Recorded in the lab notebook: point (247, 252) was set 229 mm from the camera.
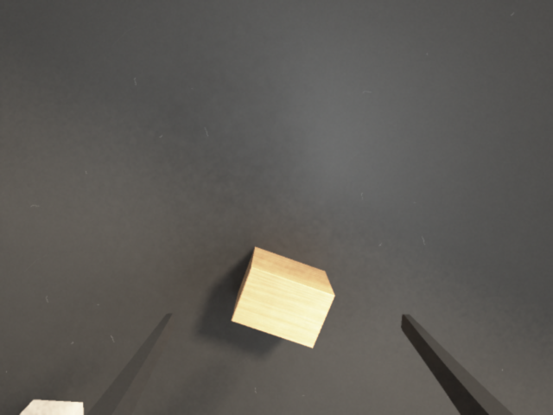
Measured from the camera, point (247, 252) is 229 mm away.
